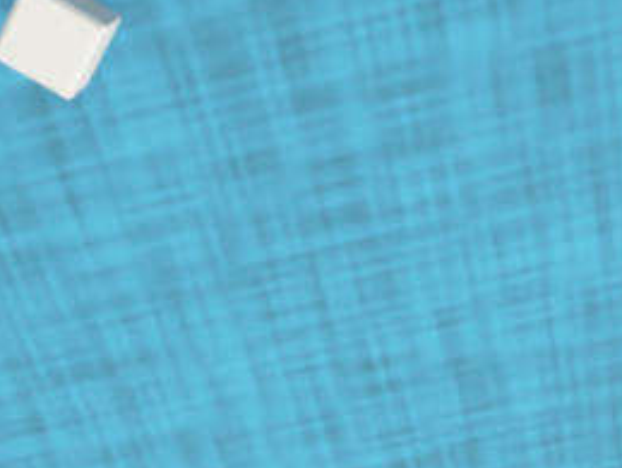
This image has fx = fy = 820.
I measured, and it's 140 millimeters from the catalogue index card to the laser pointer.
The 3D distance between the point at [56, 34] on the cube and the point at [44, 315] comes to 85 millimeters.
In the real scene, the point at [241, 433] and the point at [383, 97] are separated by 110 millimeters, point to point.
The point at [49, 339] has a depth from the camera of 235 millimeters.
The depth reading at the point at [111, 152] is 215 millimeters.
